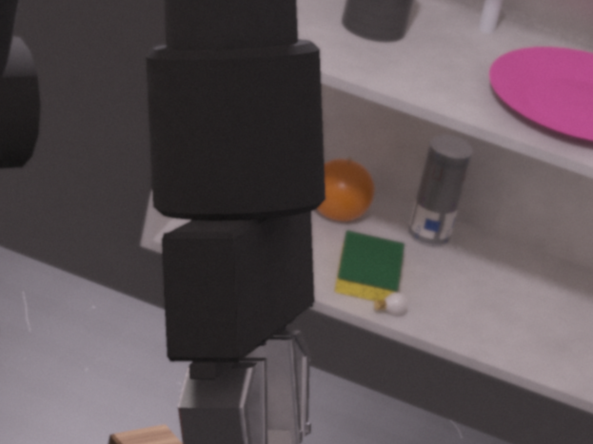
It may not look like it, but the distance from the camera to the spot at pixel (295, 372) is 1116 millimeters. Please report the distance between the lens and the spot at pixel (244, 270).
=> 1039 millimeters
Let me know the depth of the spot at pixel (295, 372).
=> 1116 millimeters
